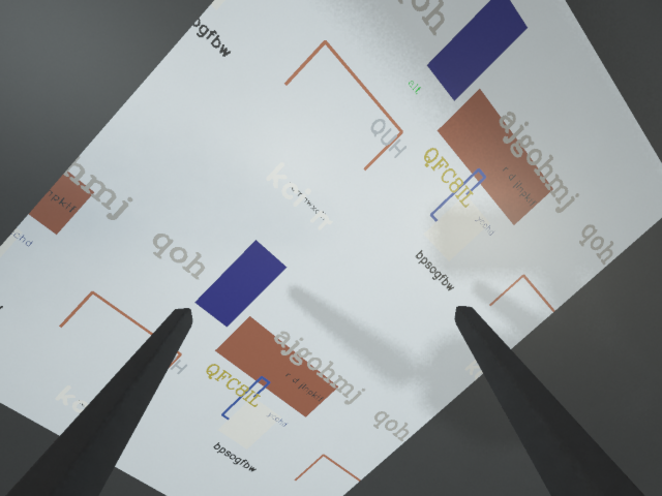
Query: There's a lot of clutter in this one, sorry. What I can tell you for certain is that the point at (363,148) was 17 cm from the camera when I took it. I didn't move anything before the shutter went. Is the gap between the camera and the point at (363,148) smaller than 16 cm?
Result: No.
